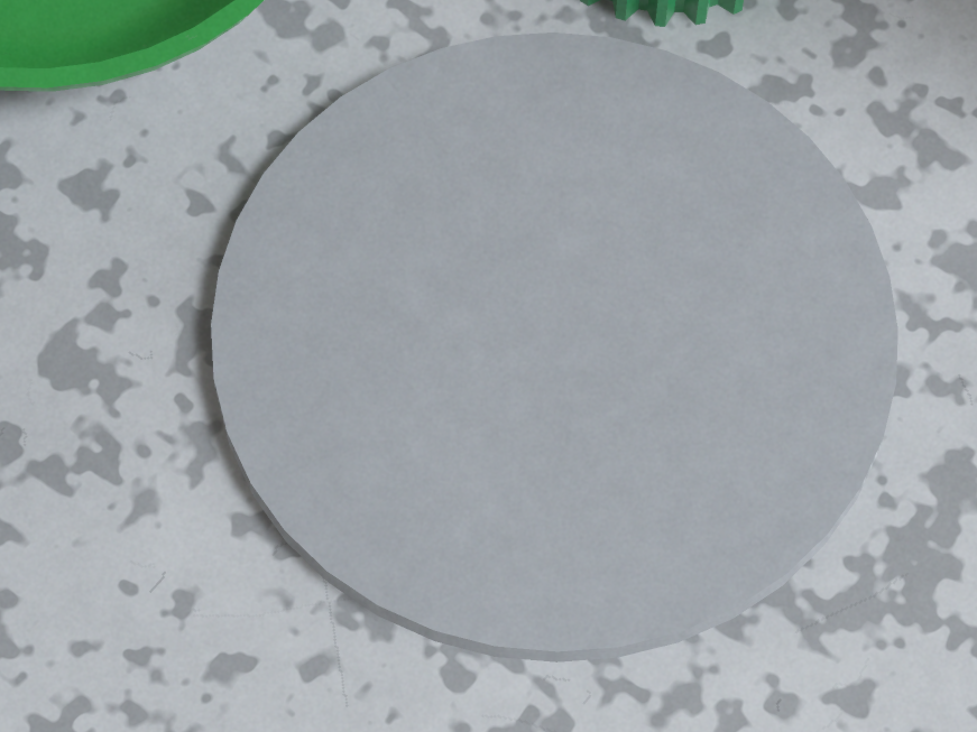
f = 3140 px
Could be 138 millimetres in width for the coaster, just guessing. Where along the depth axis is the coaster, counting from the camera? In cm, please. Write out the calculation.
Physical size ≈ 9.3 cm
Endpoints: (213, 317), (895, 377)
Apparent size = √((895 − 213)² + (377 − 317)²) = 685 px
Distance from the camera = focal length × physical size / apparent size = 3140 × 9.3 / 685 = 42.6 cm
